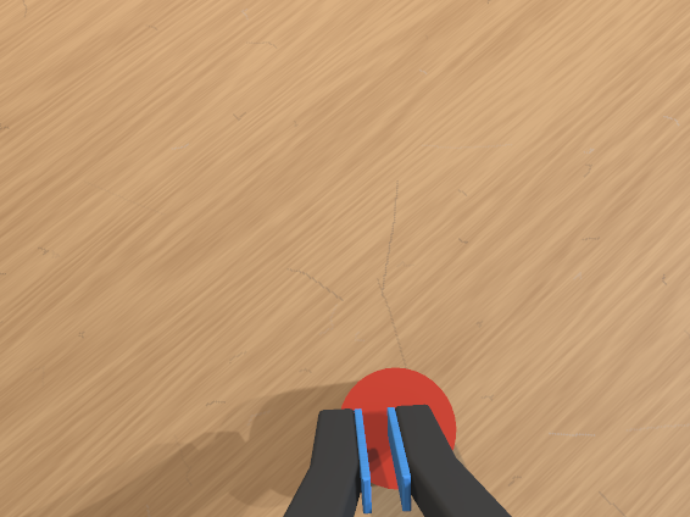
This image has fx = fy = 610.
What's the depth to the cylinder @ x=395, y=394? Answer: approx. 17.6 centimeters
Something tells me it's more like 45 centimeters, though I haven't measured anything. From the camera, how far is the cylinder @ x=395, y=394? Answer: approx. 17.6 centimeters
